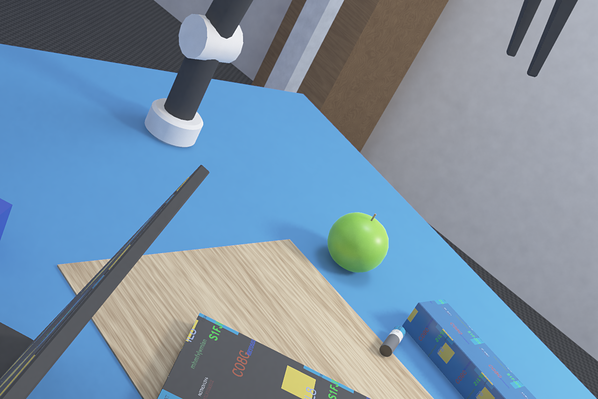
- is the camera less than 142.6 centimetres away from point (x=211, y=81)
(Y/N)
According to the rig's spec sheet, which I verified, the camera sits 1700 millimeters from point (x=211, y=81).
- N
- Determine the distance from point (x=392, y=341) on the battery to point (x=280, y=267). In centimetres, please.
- 20.9 centimetres
